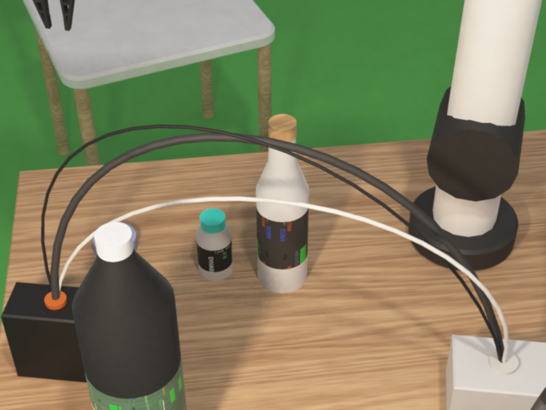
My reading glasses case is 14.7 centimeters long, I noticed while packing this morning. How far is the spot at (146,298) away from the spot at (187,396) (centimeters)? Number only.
27.5
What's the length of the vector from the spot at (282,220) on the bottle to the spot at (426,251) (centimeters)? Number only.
21.3
